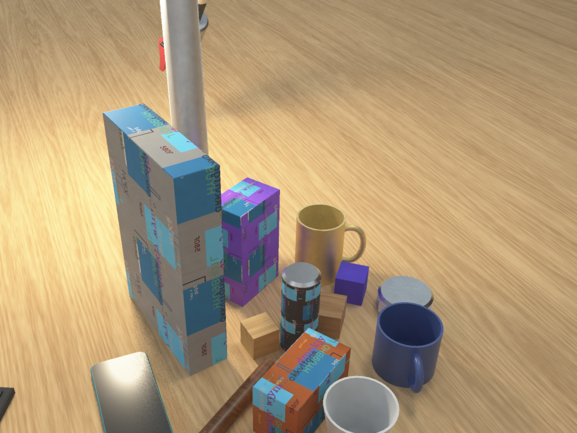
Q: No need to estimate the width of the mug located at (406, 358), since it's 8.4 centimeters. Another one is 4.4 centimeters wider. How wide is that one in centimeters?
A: 12.8 centimeters
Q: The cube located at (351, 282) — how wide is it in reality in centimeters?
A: 4.8 centimeters
